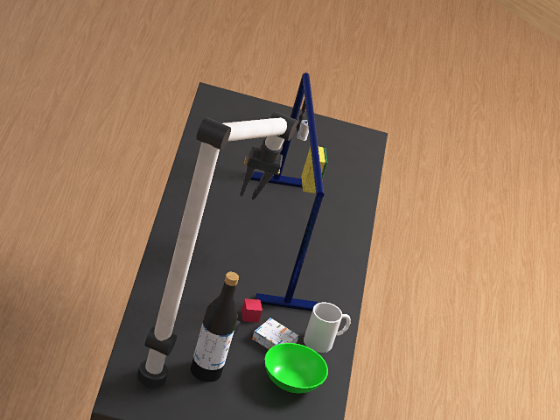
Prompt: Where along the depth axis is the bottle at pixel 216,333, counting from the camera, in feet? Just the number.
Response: 13.6

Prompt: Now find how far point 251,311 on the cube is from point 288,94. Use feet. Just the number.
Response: 8.8

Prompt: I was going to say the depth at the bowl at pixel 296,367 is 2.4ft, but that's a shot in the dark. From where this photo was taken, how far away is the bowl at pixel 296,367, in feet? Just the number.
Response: 14.2

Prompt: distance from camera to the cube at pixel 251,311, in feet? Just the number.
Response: 14.5

